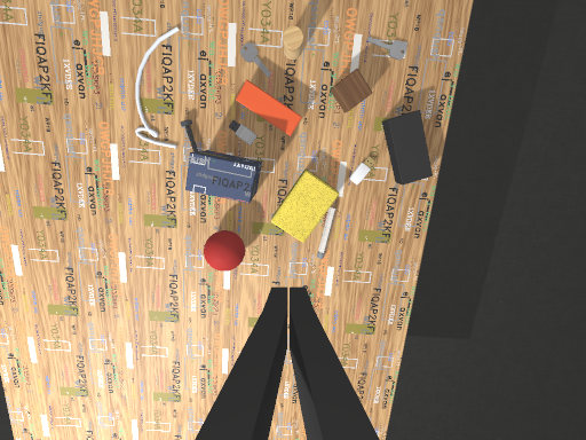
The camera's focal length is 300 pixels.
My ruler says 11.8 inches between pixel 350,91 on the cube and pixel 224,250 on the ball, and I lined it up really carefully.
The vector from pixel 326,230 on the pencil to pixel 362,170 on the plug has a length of 4.6 inches.
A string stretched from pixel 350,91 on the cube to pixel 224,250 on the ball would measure 11.8 inches.
